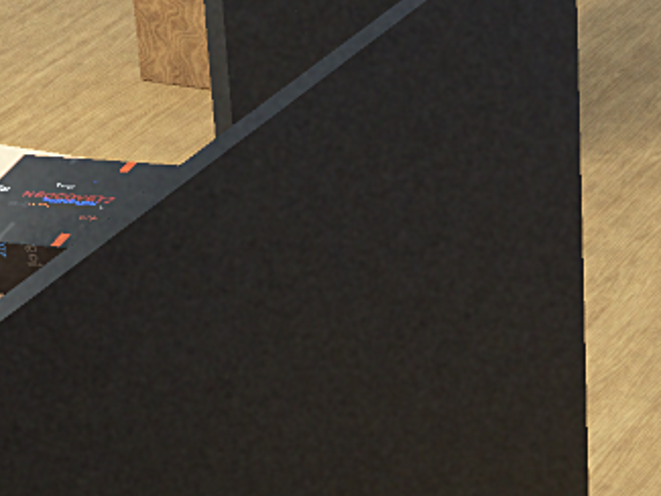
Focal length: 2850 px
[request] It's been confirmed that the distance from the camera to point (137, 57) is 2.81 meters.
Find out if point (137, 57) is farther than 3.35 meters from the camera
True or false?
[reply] false
